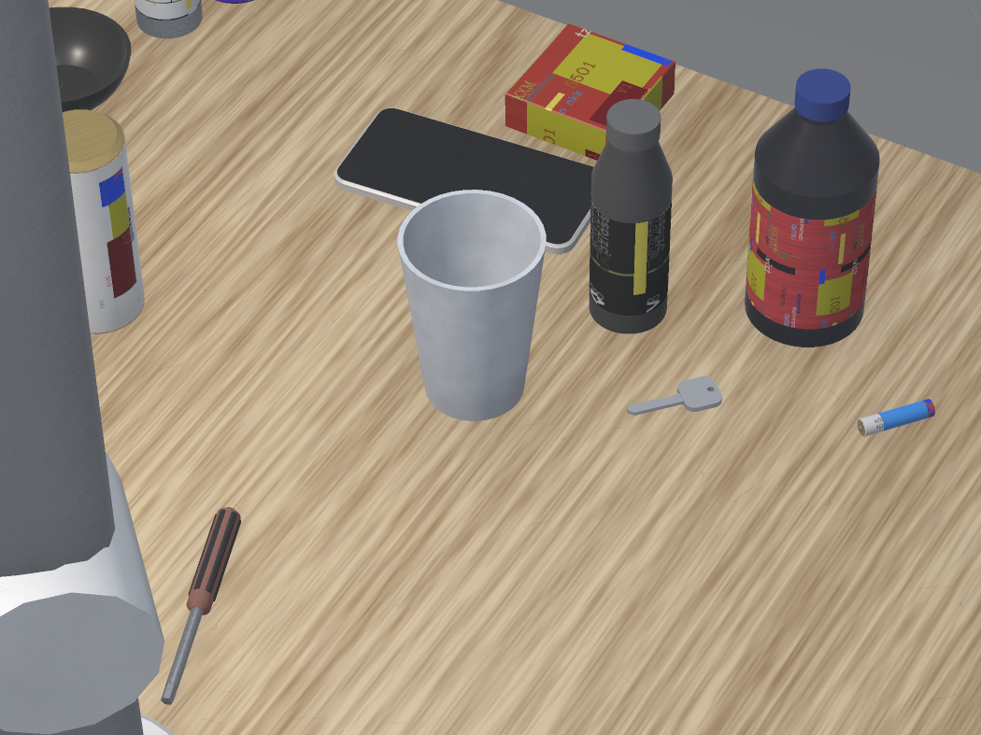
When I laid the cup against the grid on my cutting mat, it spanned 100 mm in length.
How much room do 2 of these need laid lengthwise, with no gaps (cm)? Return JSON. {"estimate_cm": 20}
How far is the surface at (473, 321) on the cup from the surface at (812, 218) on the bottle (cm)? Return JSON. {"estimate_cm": 16}
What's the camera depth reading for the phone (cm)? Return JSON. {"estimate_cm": 147}
